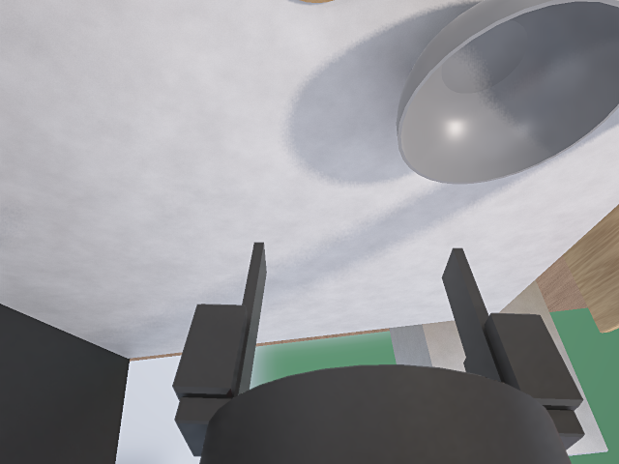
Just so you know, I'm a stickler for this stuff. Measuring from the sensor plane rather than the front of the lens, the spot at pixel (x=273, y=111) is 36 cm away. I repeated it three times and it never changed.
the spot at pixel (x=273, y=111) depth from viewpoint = 36 cm
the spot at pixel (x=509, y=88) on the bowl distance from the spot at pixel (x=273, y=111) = 22 cm
